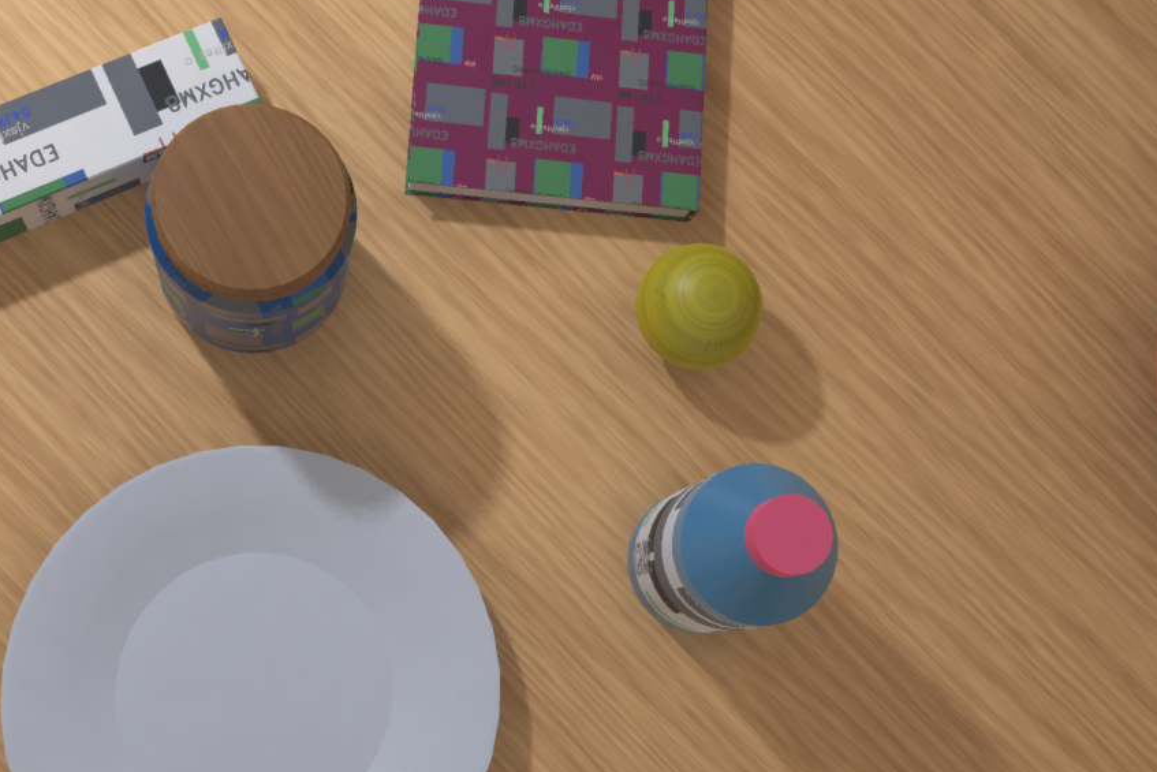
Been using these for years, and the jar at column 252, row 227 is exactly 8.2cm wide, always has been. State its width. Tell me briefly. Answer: 8.2cm
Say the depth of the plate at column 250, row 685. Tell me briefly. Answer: It's 73.4cm away.
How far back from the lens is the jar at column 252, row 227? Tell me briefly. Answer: It's 66.3cm away.
